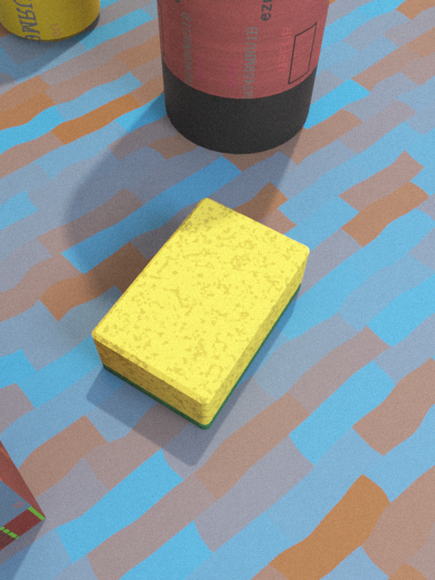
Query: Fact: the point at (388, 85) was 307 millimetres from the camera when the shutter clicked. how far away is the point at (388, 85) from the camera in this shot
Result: 307 millimetres.
